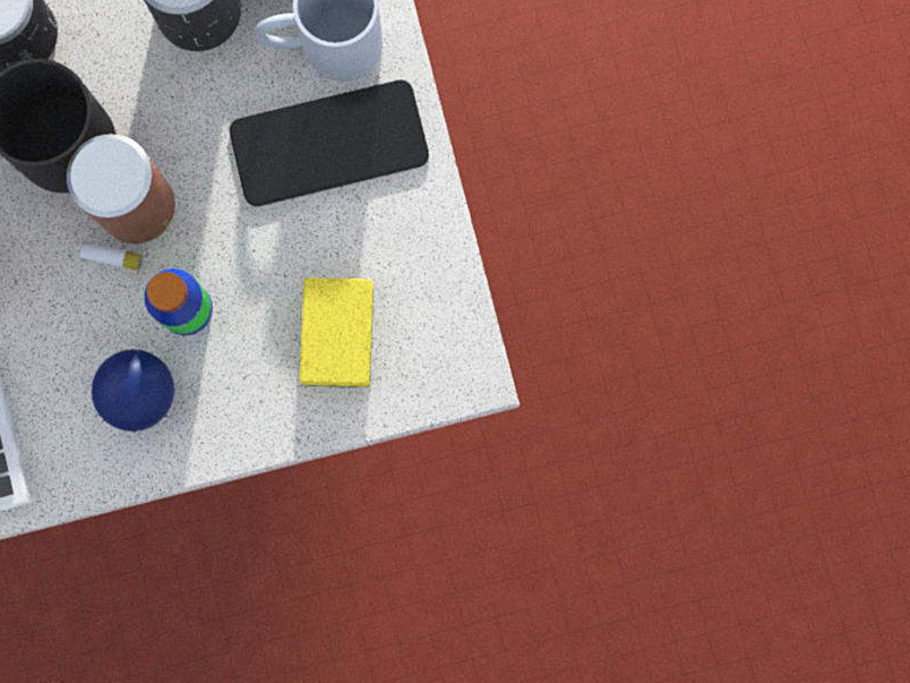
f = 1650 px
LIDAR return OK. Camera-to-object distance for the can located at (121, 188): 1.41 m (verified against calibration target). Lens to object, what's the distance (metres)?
1.41 m
